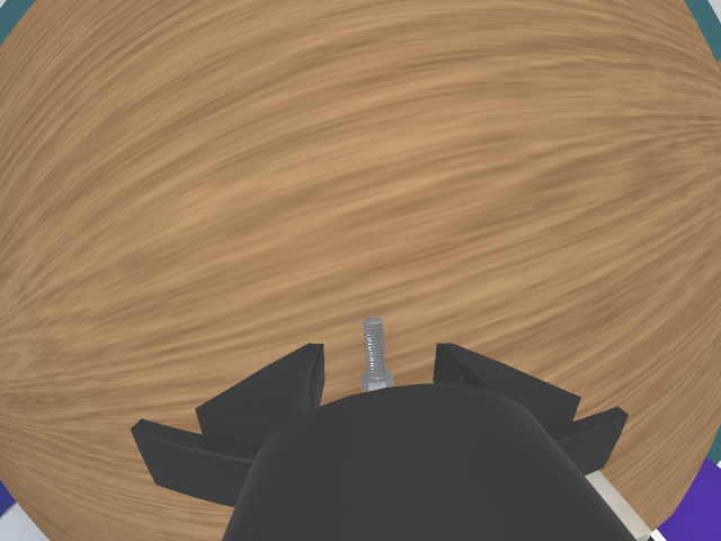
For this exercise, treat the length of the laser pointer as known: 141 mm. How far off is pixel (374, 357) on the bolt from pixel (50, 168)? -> 240 mm
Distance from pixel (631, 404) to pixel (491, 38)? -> 251 mm
